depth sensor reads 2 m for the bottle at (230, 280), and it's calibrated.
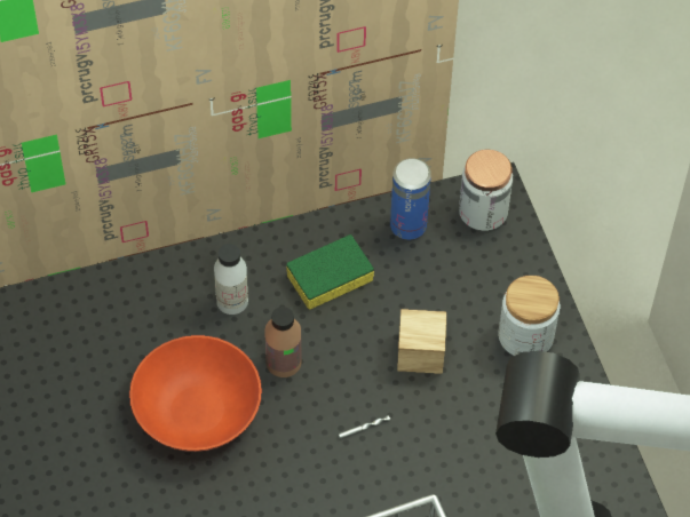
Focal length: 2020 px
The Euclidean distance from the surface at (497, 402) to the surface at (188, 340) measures 0.3 m.
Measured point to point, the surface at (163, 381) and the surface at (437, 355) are 0.3 m apart.
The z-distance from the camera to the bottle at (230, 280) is 2 m.
